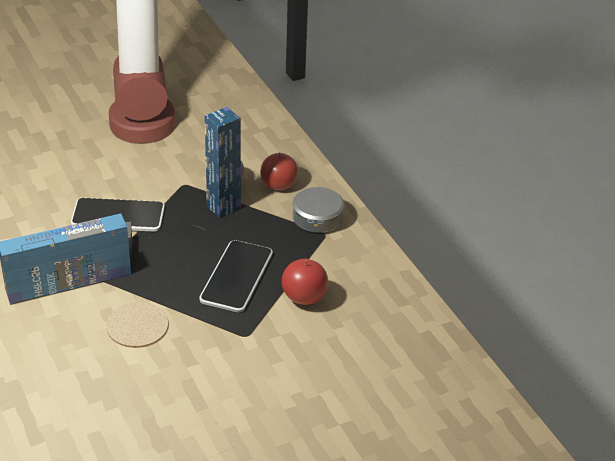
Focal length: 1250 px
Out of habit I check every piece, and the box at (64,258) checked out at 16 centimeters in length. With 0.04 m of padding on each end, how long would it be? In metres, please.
0.24 m.
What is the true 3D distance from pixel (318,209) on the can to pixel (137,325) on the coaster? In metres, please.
0.3 m.
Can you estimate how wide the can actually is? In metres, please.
0.07 m.
